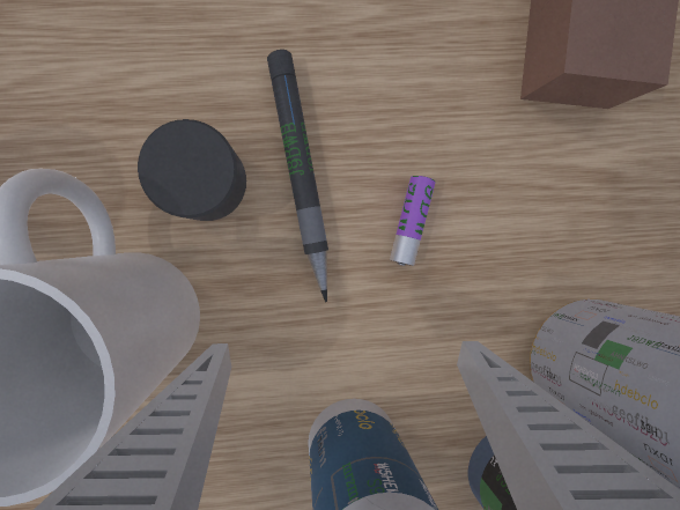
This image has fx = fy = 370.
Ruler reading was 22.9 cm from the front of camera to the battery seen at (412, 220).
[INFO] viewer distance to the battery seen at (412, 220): 22.9 cm
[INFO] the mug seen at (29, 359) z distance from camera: 17.7 cm
